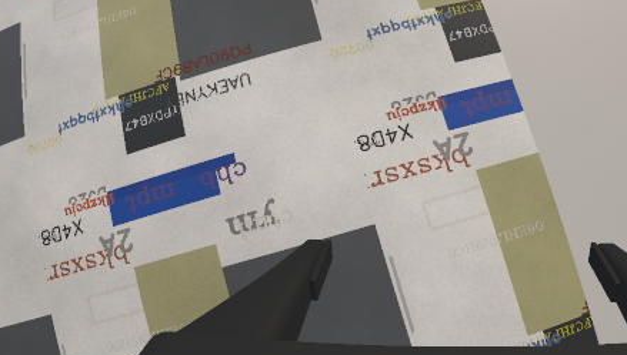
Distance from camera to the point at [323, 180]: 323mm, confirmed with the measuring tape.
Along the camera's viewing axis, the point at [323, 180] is 323mm out.
